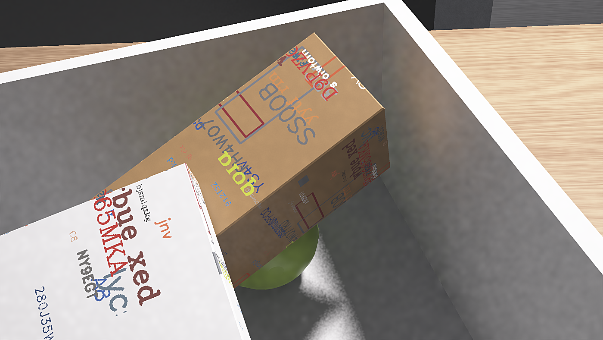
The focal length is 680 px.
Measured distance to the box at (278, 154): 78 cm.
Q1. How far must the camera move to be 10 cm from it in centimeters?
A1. Going by the figure you gave, it's 68 cm.

